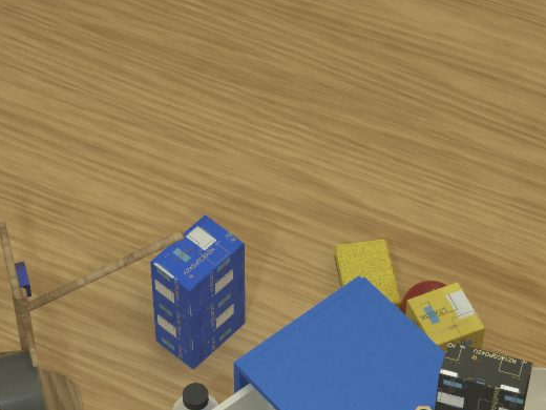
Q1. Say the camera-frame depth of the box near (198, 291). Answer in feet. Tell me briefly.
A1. It's roughly 7.7 ft from the lens.

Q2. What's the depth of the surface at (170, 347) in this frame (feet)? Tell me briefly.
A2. 8.1 ft or so.

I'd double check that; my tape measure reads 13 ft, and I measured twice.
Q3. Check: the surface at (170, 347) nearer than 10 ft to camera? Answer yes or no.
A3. no

